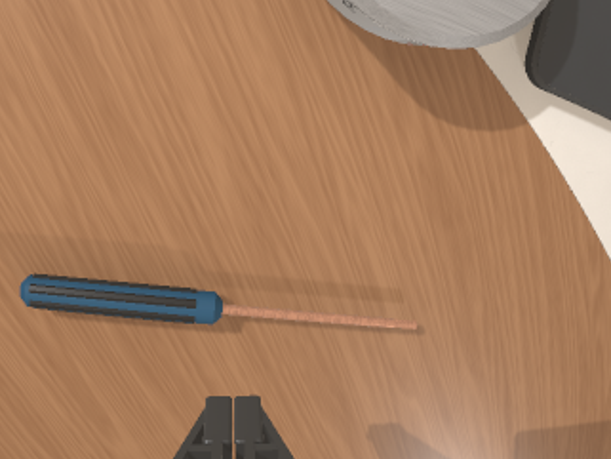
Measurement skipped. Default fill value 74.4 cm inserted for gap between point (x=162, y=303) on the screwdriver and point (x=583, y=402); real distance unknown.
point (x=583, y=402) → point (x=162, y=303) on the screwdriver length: 22.7 cm
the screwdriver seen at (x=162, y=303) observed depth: 18.9 cm
